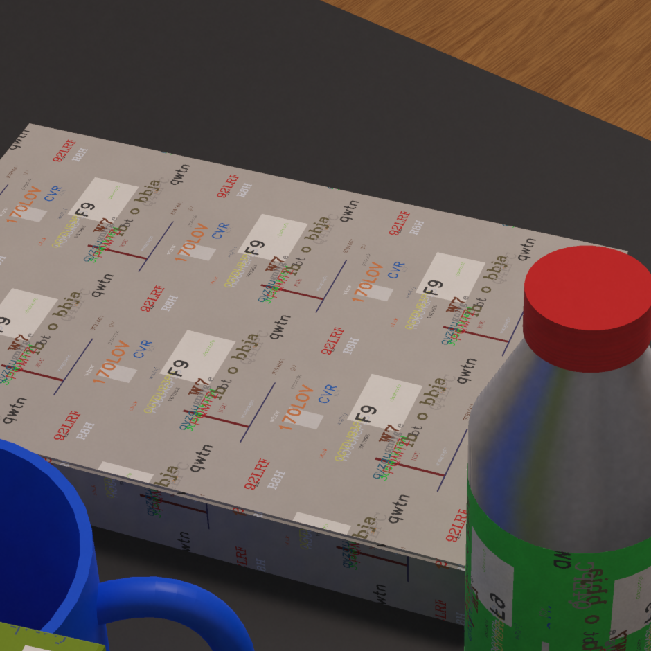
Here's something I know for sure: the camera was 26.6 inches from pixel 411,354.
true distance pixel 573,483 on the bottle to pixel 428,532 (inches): 4.4
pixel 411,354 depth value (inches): 26.6
